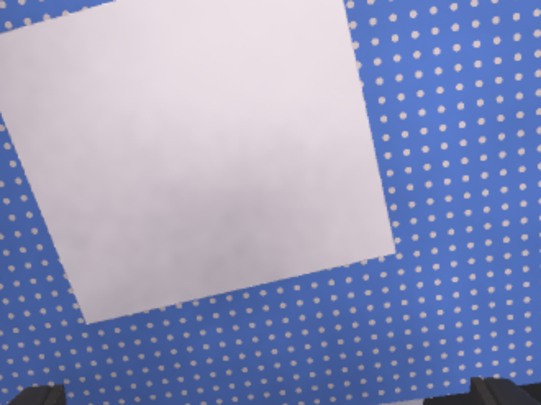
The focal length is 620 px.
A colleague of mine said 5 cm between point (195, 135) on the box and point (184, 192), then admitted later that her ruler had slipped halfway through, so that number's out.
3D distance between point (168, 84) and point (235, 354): 24 cm.
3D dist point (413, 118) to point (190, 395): 29 cm.
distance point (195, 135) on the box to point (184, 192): 4 cm.
